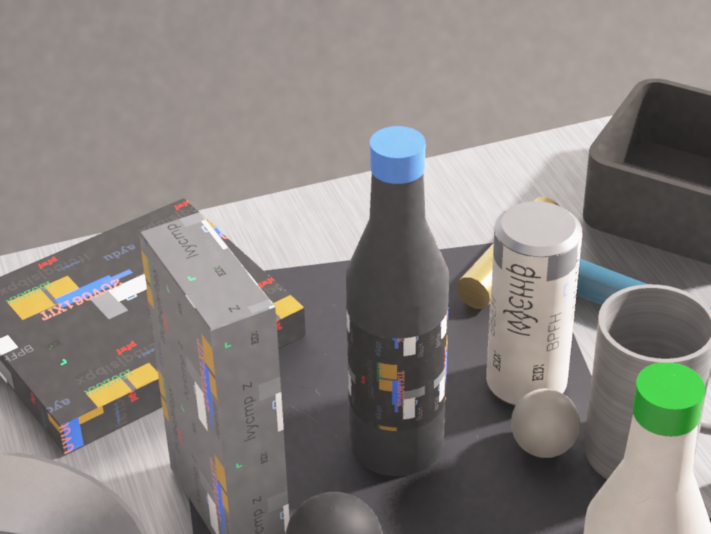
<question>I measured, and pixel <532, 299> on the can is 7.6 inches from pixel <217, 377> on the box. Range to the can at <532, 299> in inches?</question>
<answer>30.7</answer>
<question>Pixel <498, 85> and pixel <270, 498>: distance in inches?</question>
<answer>70.9</answer>
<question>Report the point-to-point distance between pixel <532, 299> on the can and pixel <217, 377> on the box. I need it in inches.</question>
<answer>7.6</answer>
